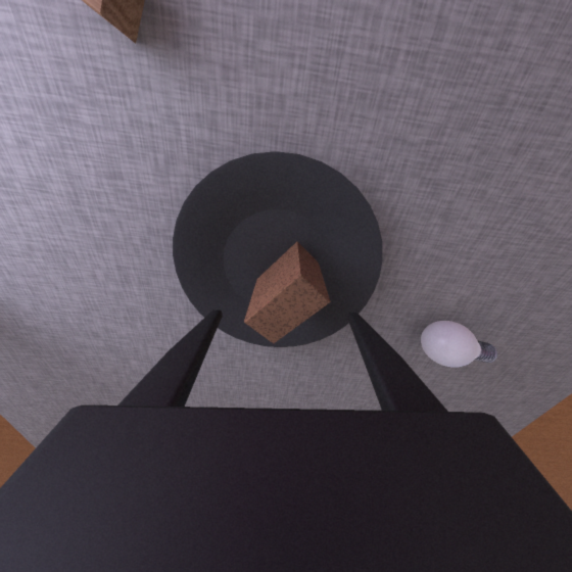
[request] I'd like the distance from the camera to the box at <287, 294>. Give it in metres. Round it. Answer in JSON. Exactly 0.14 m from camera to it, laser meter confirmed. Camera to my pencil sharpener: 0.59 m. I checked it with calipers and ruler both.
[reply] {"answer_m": 0.14}
